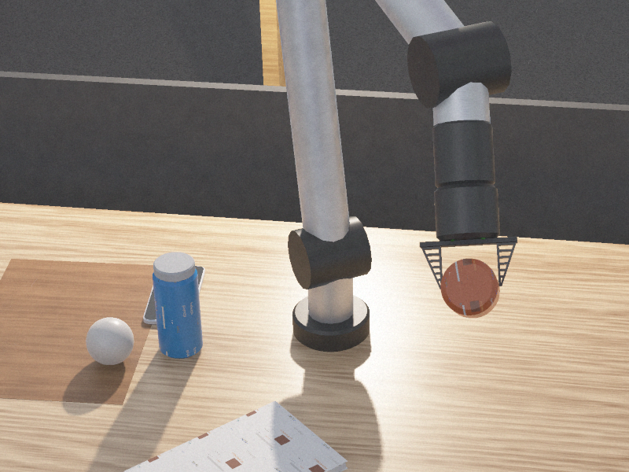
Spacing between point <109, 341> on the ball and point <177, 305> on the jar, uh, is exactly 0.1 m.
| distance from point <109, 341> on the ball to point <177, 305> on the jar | 0.1 m |
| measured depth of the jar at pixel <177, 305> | 2.2 m |
